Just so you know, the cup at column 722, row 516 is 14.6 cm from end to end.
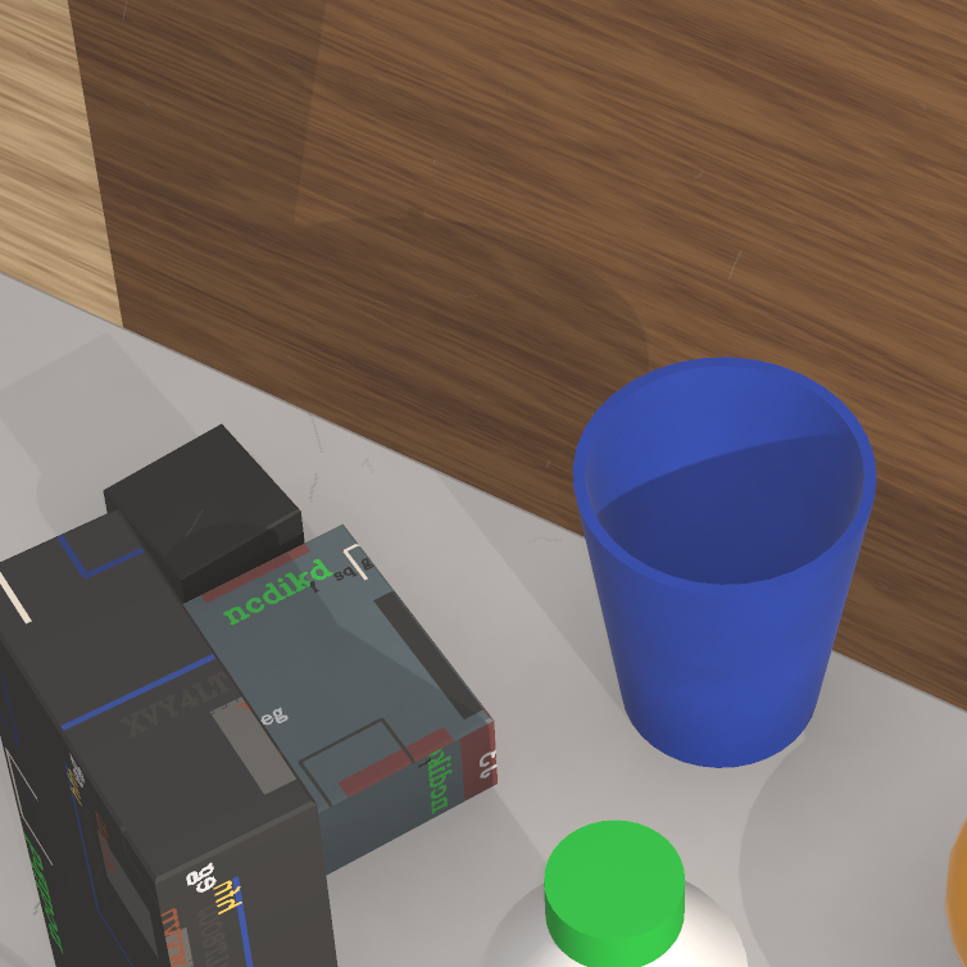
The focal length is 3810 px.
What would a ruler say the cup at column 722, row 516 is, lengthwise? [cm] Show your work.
Physical span ≈ 14.6 cm (given)
No estimate is needed, so the answer is 14.6 cm.
